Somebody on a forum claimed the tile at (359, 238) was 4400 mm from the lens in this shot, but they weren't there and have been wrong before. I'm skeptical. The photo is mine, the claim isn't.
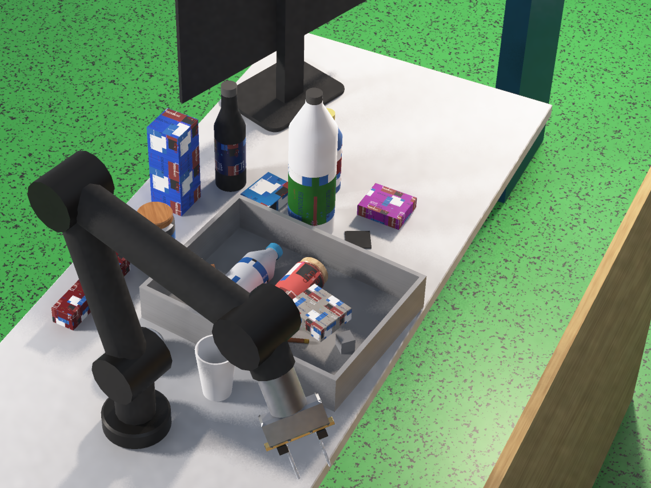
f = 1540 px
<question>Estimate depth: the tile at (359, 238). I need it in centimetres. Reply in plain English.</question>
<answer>The tile at (359, 238) is at a depth of 288 centimetres.</answer>
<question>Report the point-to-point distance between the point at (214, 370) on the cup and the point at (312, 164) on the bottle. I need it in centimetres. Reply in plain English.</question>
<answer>The 3D distance between the point at (214, 370) on the cup and the point at (312, 164) on the bottle comes to 45 centimetres.</answer>
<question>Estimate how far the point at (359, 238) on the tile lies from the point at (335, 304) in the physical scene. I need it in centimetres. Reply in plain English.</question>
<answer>In the real scene, the point at (359, 238) on the tile and the point at (335, 304) are separated by 27 centimetres, point to point.</answer>
